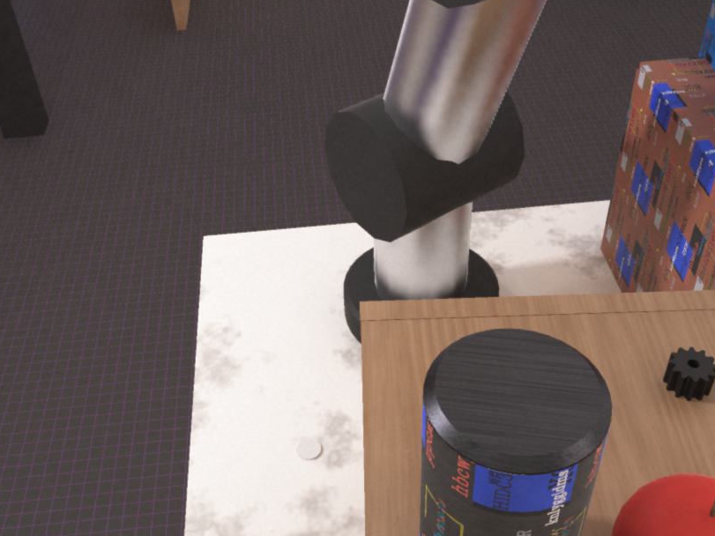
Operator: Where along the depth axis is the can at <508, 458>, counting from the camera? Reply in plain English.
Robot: That's 27.9 centimetres.
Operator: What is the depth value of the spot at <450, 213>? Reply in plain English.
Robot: Looks like 65 centimetres.
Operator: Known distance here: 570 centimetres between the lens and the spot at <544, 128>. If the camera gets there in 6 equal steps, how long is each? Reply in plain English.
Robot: That comes to 95 centimetres.
